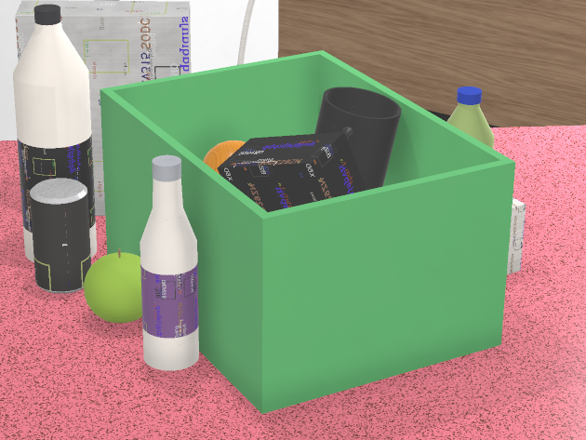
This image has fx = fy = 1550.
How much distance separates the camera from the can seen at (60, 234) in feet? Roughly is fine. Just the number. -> 6
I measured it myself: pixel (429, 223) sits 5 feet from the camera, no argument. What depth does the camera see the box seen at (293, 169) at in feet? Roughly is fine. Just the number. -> 5
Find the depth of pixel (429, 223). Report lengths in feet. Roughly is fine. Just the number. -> 5
